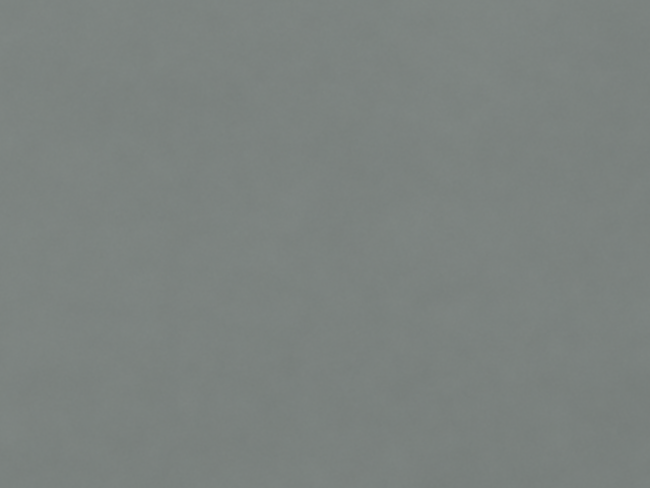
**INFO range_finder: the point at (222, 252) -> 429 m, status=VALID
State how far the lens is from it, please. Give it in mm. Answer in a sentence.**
It looks closer to 429 mm, so I'd double-check that 429 m.

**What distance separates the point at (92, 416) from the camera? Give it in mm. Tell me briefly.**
Looks like 463 mm.

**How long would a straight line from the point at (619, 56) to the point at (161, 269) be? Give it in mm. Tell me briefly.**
Estimated: 88 mm.

